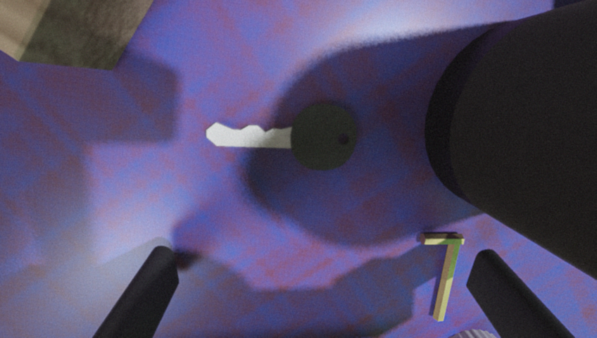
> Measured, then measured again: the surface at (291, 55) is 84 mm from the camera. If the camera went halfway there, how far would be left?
42 mm
